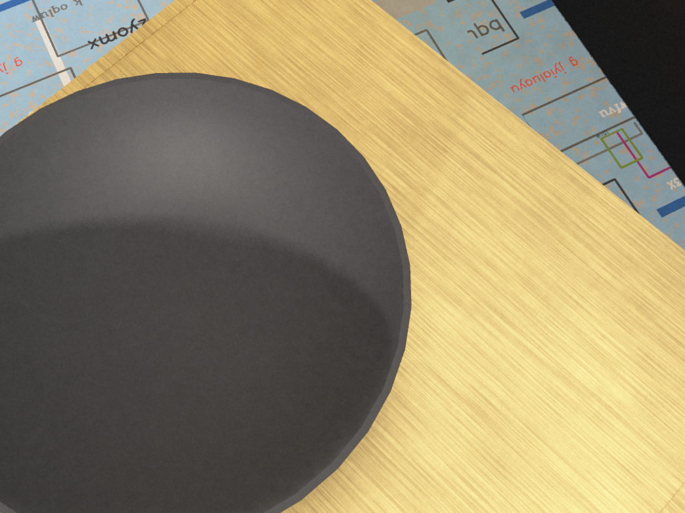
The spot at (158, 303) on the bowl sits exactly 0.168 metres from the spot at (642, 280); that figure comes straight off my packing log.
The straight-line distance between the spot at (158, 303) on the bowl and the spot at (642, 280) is 0.168 metres.
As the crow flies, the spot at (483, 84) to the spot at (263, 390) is 0.312 metres.
